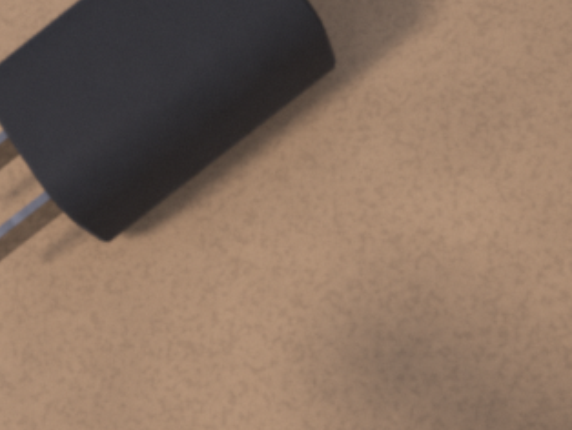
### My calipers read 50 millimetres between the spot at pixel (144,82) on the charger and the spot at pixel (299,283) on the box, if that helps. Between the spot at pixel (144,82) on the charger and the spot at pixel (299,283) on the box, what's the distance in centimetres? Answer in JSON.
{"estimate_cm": 5}

